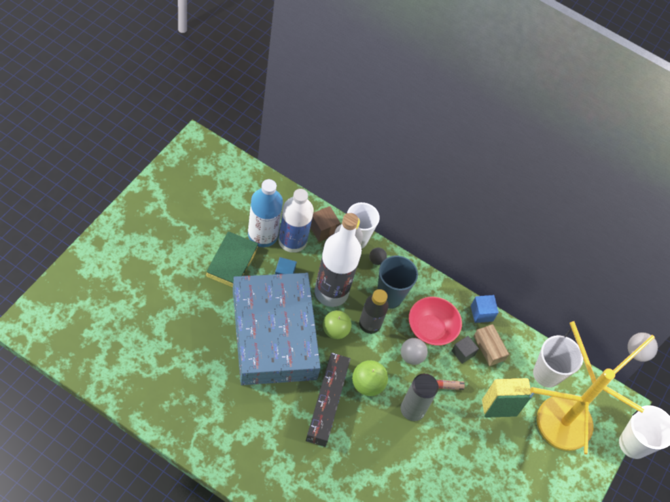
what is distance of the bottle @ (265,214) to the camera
Roughly 2.12 meters
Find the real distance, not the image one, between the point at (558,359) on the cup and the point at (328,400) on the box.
Roughly 0.48 meters
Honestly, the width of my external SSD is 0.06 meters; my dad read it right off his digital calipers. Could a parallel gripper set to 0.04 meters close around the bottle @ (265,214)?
No
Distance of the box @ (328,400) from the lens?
Roughly 2.03 meters
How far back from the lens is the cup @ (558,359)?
Roughly 2.06 meters
